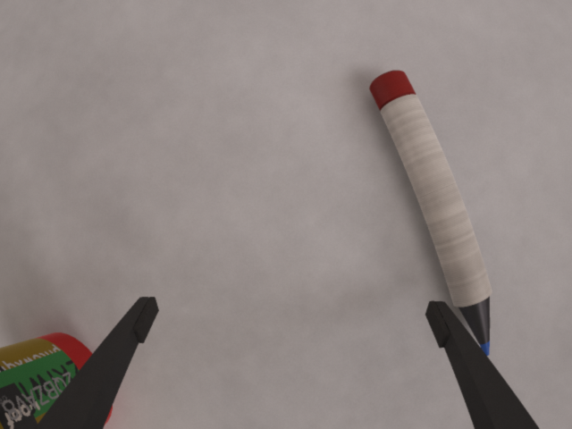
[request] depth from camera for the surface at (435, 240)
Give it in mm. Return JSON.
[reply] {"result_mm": 112}
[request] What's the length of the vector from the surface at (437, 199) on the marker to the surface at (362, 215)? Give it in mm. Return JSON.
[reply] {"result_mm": 29}
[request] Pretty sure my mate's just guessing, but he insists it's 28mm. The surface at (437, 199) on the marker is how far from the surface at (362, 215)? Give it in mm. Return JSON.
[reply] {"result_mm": 29}
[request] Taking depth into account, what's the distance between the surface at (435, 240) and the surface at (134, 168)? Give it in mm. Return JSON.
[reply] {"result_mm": 126}
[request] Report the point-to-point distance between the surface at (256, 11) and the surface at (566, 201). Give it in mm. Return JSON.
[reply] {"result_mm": 169}
